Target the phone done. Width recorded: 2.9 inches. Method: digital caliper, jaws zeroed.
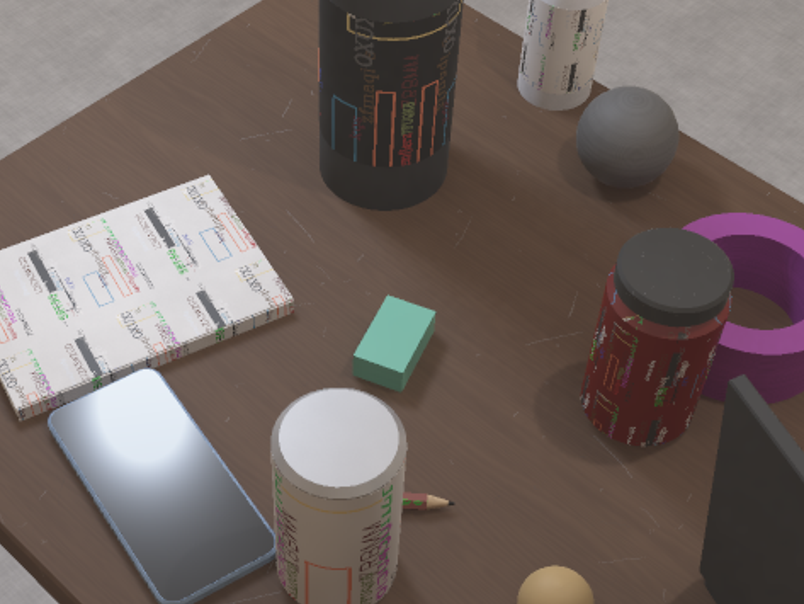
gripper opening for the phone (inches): 2.9
